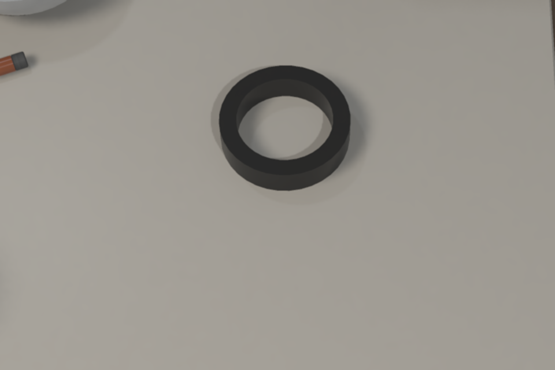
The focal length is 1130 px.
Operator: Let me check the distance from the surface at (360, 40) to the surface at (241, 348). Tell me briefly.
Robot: Close to 0.292 m.
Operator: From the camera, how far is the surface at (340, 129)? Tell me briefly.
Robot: Roughly 0.881 m from the viewpoint.
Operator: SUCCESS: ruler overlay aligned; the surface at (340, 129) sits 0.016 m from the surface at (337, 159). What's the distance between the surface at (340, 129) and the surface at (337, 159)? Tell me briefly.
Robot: 0.016 m
